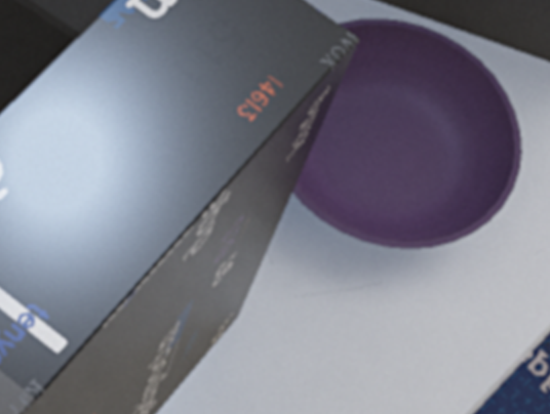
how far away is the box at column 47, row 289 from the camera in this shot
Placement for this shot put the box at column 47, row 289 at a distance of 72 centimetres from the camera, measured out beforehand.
72 centimetres
